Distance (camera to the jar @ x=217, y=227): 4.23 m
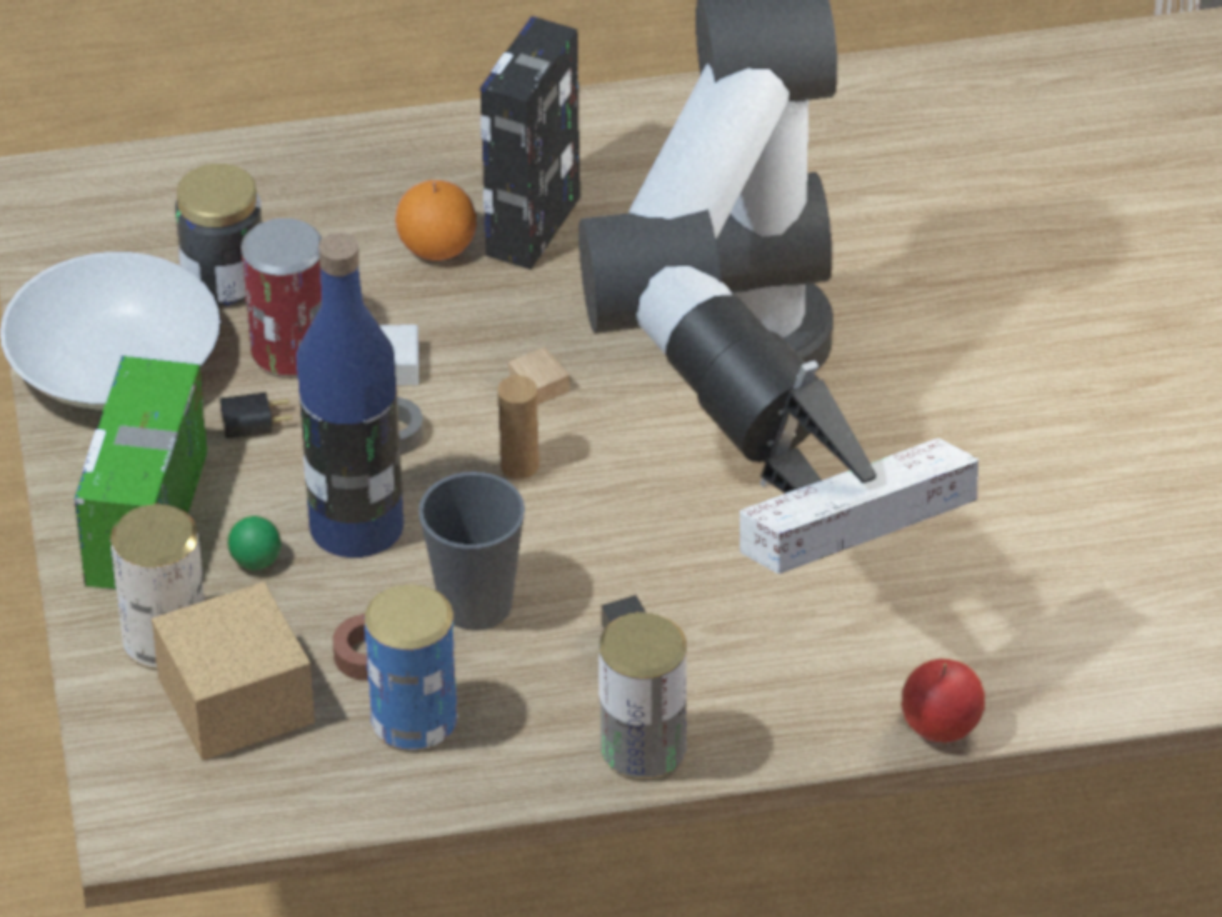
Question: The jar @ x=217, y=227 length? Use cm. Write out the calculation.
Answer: Depth = 423.0 cm, as given
Opposite edges: (218, 164), (218, 305)
Apparent span = 305 − 164 = 141 px
Focal length ≈ 5130 px
True span = depth × apparent span ÷ focal length = 423.0 × 141 ÷ 5130 = 11.6 cm
